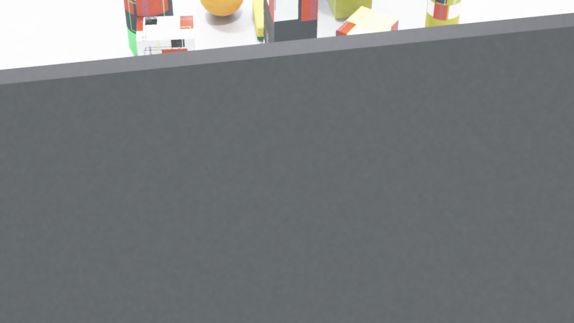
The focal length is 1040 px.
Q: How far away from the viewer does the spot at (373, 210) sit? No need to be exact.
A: 100 centimetres
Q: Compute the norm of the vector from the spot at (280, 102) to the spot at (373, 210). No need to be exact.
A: 17 centimetres
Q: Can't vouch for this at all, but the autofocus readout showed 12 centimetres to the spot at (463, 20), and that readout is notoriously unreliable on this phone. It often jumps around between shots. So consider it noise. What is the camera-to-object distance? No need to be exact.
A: 315 centimetres
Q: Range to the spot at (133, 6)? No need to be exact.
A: 161 centimetres
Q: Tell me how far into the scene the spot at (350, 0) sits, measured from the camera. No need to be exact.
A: 173 centimetres
